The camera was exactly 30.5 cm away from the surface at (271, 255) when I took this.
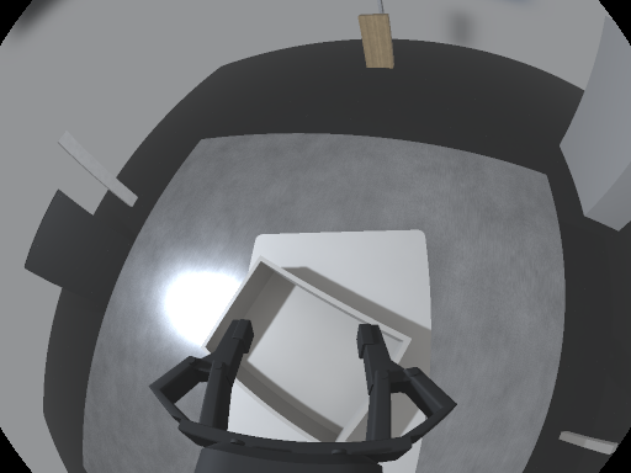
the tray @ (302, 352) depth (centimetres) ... 23.3
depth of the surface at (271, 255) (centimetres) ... 30.5
